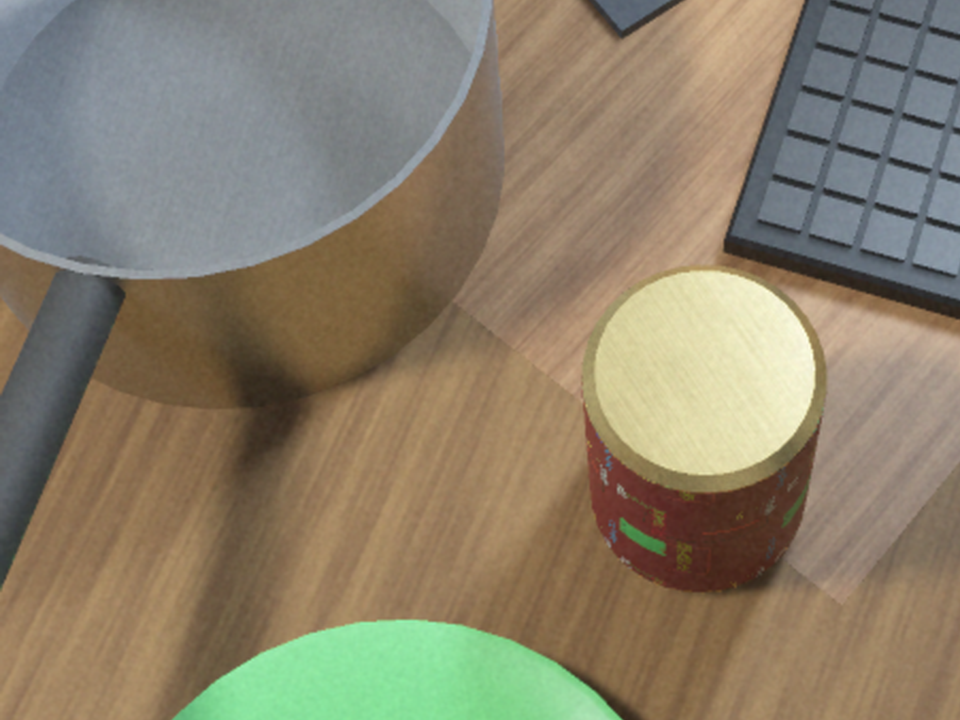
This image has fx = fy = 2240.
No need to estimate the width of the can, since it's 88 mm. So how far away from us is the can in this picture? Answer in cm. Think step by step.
True size = 8.8 cm, as given
Endpoints: (586, 428), (818, 428)
Apparent size = 818 − 586 = 232 px
Depth = focal length × true size / apparent size = 2240 × 8.8 / 232 = 85.0 cm
